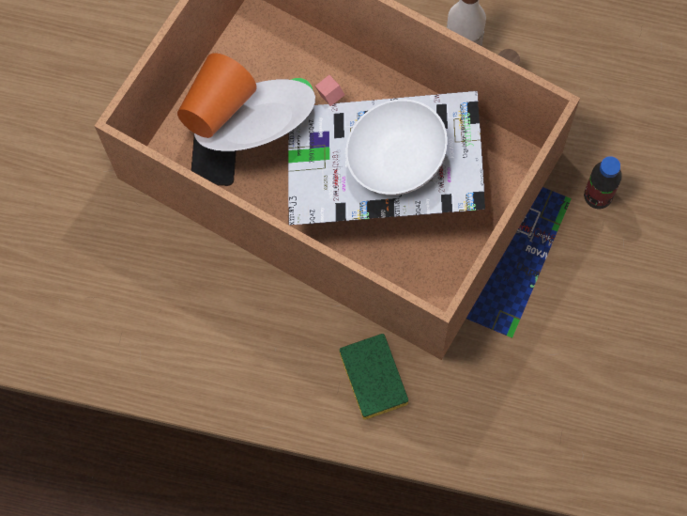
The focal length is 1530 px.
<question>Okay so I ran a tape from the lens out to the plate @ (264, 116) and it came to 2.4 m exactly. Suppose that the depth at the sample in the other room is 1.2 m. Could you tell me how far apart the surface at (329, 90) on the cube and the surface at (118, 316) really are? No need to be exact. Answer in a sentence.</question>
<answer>A string stretched from the surface at (329, 90) on the cube to the surface at (118, 316) would measure 0.5 m.</answer>
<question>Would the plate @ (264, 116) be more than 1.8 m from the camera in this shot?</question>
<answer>Yes</answer>
